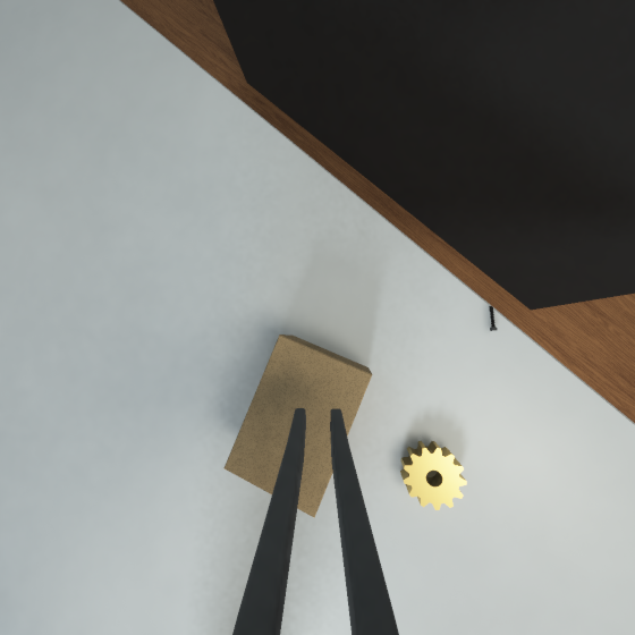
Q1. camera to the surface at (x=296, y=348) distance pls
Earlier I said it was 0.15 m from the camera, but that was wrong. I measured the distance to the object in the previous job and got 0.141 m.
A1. 0.179 m

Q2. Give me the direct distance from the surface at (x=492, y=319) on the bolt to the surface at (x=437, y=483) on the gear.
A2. 0.133 m

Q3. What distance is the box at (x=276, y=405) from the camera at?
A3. 0.178 m

